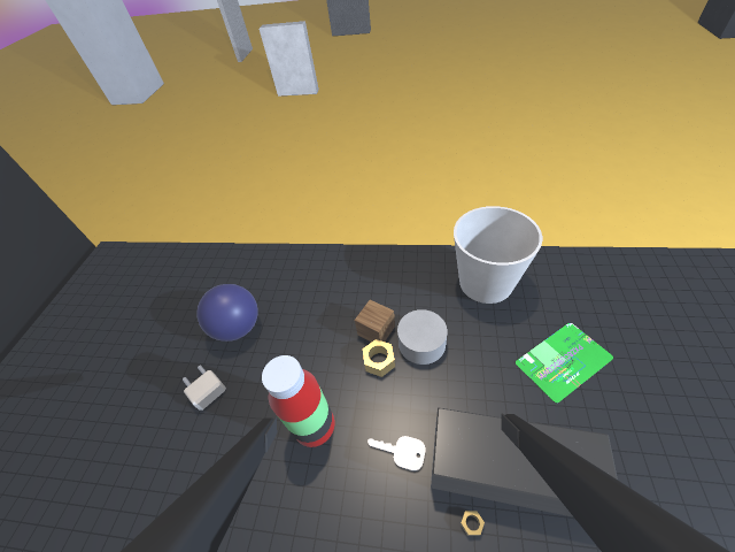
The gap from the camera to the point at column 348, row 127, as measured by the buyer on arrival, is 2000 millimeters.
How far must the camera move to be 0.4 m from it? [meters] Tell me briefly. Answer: That would be 1.6 m.
